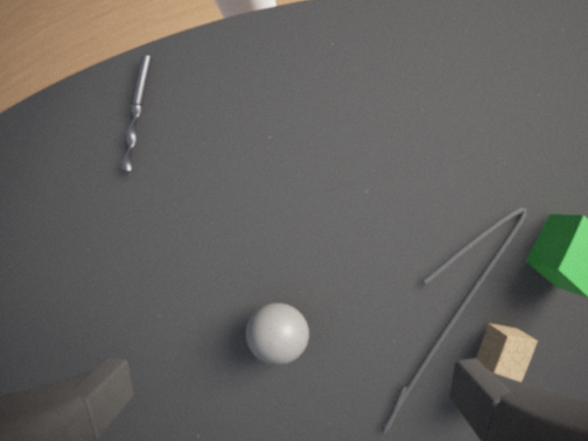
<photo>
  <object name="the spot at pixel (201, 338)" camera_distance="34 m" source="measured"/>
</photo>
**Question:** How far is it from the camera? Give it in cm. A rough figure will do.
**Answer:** 34 m can't be right. It looks like about 34 centimeters.

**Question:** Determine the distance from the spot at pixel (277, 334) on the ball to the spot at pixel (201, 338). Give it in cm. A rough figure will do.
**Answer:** 11 centimeters

